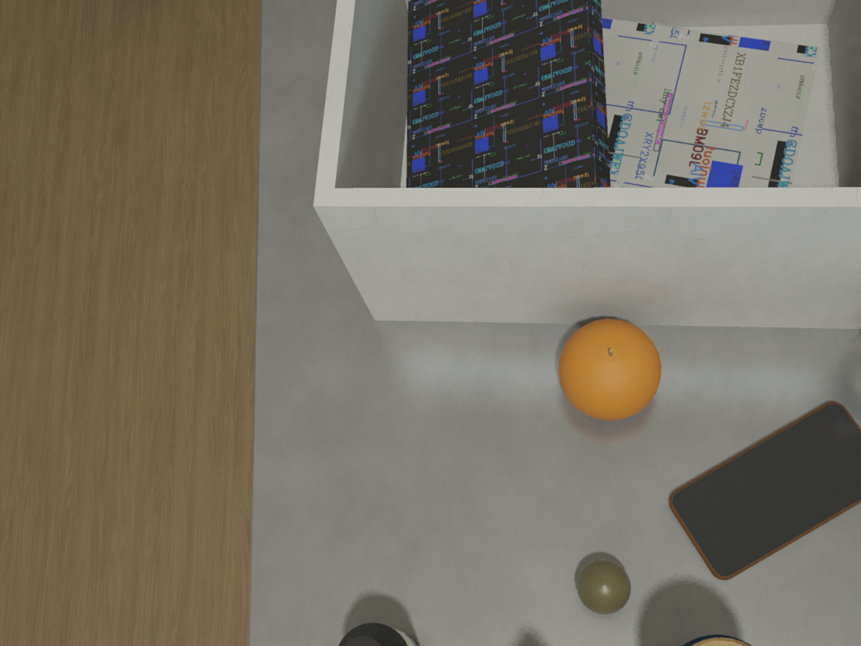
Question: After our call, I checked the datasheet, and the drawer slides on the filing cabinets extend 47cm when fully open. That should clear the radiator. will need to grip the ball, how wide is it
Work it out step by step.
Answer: Depth ≈ 76.5 cm
Endpoints: (584, 567), (623, 606)
Span in the image = √((623 − 584)² + (606 − 567)²) = 55 px
Focal length ≈ 1050 px
True span = depth × span in the image / focal length = 76.5 × 55 / 1050 = 4.0 cm
